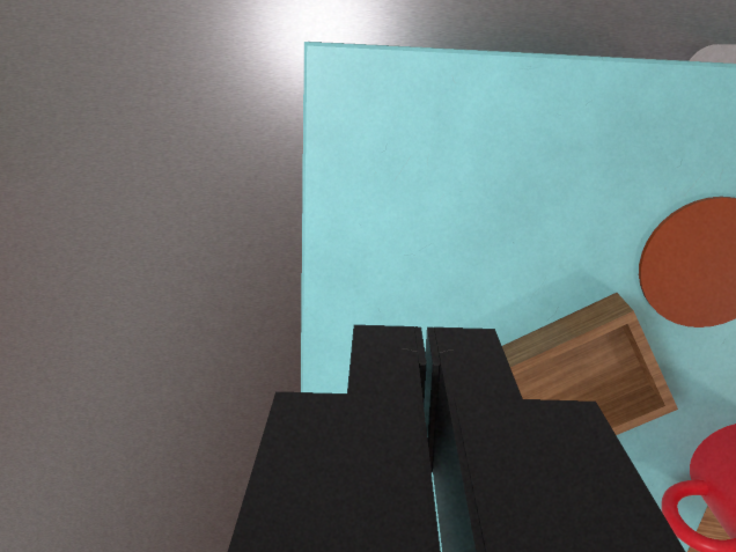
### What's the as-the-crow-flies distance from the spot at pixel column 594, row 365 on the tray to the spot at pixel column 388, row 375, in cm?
34.8 centimeters

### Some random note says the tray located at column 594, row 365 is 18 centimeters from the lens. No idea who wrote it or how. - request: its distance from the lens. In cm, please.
41.5 centimeters

